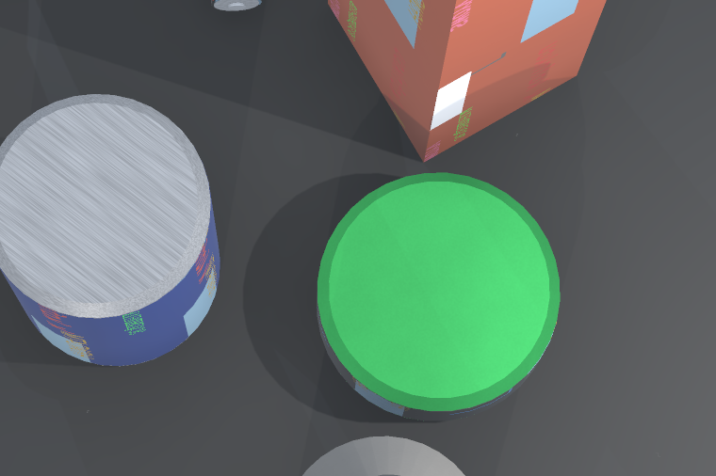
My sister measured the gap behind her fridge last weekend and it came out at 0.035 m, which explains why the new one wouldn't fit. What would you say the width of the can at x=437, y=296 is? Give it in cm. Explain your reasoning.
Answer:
Depth: about 92.9 cm
Edges: (317, 297), (559, 297)
Span in the image = 559 - 317 = 242 px
Focal length: about 2670 px
Actual span = depth * span in the image / focal length = 92.9 * 242 / 2670 = 8.4 cm
